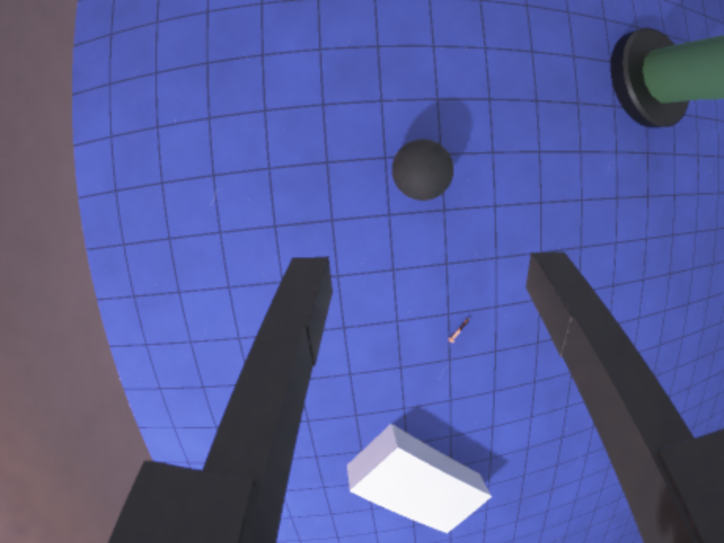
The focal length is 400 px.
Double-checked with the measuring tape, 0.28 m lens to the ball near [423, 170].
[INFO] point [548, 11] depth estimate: 0.3 m
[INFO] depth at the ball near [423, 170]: 0.28 m
